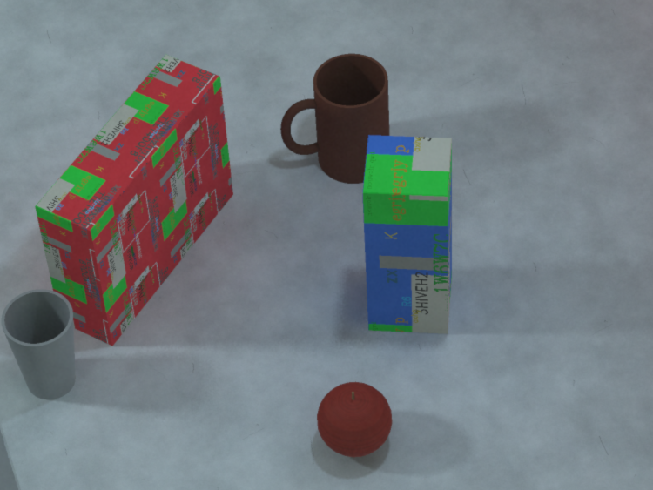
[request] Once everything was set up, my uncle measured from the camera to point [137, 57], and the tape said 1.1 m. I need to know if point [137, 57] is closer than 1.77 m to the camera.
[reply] Yes.
